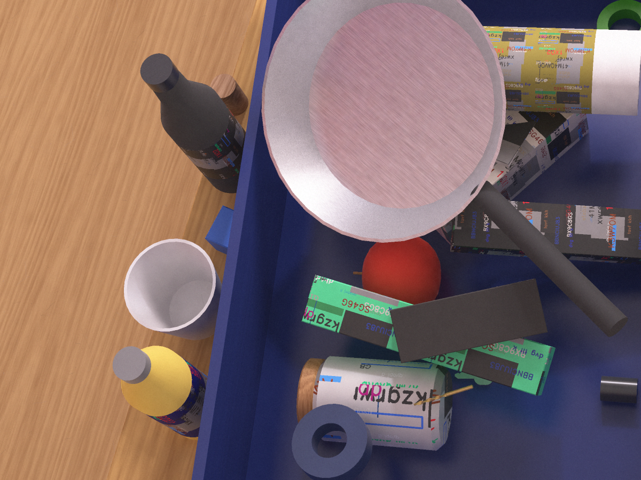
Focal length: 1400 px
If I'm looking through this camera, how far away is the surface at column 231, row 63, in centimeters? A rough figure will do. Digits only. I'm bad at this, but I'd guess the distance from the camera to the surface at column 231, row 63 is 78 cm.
253
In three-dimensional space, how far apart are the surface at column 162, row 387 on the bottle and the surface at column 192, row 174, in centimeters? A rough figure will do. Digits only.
129
